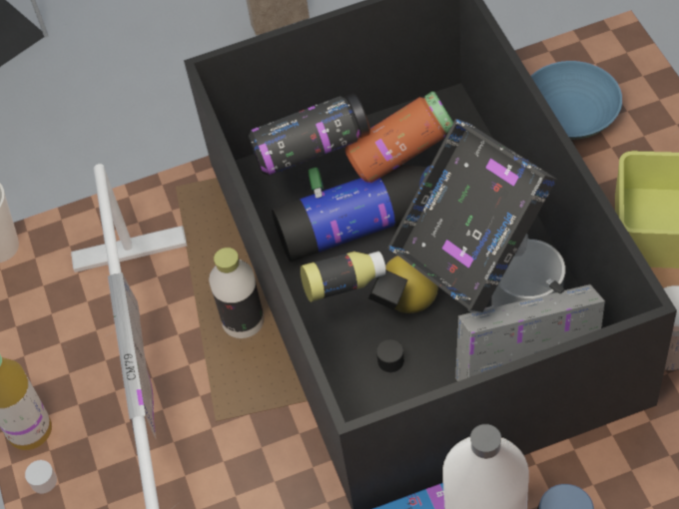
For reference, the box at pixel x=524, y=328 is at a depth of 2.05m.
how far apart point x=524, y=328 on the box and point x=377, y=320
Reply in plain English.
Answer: 0.3m
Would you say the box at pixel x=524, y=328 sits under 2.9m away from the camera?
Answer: Yes.
